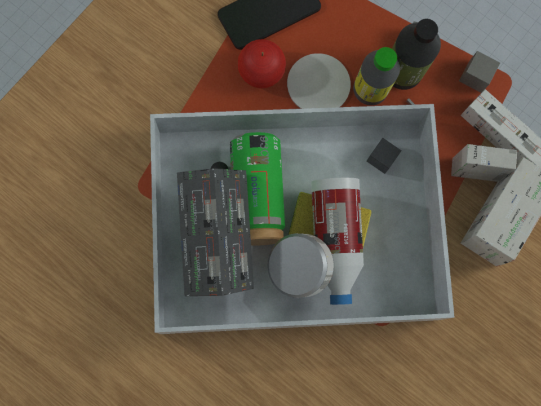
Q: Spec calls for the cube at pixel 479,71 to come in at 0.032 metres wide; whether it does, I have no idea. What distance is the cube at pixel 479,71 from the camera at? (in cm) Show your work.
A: Physical size ≈ 4.2 cm
Opposite edges: (467, 65), (492, 78)
Size in pixels = √((492 − 467)² + (78 − 65)²) = 28 px
Focal length ≈ 760 px
Depth = focal length × physical size / size in pixels = 760 × 4.2 / 28 = 114.0 cm
